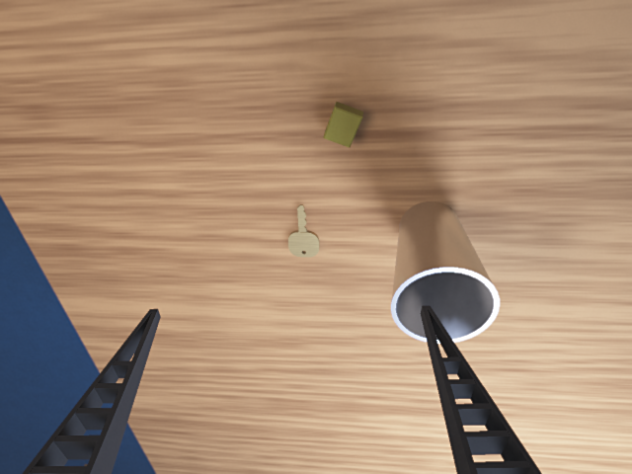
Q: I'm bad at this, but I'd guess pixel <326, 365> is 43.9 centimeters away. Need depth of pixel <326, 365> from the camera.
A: Estimated at 48.4 centimeters.
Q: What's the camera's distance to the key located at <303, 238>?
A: I'd estimate 38.1 centimeters.
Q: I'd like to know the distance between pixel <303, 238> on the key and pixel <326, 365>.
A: It comes to 17.6 centimeters.
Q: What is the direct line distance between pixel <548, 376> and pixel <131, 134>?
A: Roughly 46.3 centimeters in a straight line.
